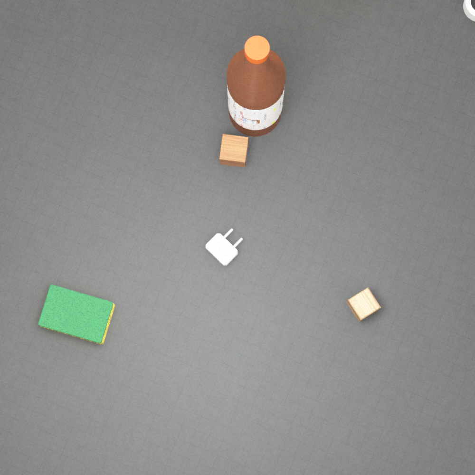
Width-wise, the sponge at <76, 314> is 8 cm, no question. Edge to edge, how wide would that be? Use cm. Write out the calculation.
True size = 8.0 cm (from the question)
So the width is 8.0 cm.
